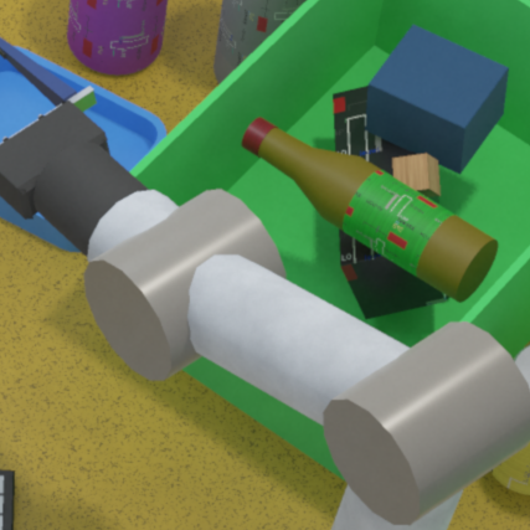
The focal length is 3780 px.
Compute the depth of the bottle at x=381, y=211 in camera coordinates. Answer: 3.1 m
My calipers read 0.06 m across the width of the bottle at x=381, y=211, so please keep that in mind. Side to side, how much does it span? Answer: 0.06 m
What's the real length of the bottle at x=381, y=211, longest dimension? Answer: 0.24 m
